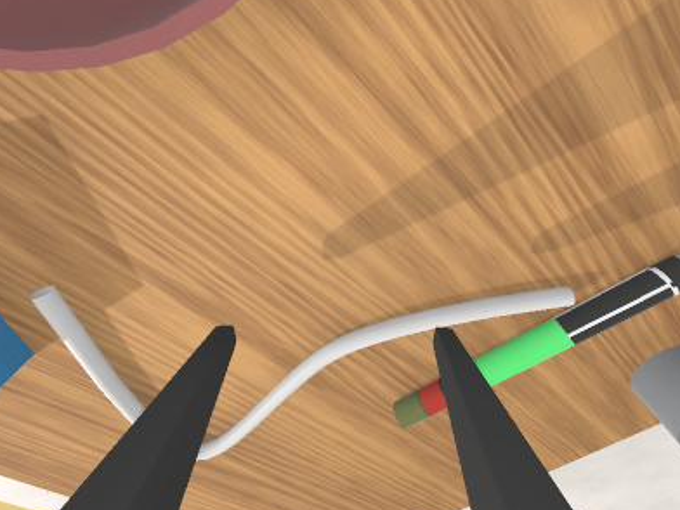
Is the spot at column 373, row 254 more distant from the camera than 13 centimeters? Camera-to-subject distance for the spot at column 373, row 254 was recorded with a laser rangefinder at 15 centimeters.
Yep

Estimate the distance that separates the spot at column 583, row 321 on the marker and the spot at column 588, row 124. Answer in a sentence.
The direct distance between the spot at column 583, row 321 on the marker and the spot at column 588, row 124 works out to 9 centimeters.

